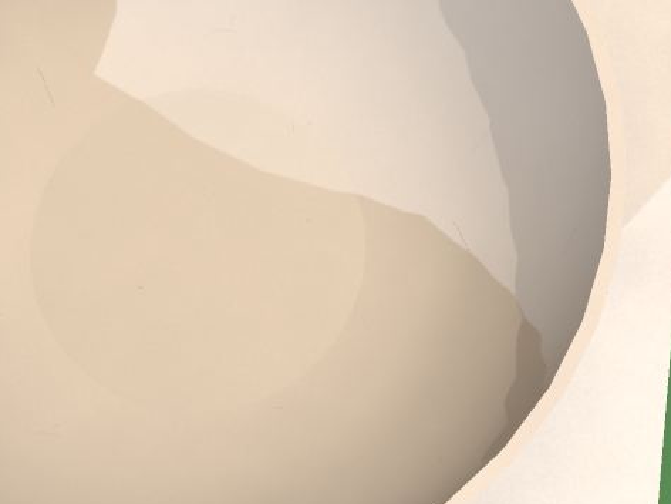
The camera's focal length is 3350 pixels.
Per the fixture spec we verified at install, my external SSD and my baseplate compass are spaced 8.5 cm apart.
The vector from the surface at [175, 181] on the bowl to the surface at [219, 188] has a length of 0.9 cm.
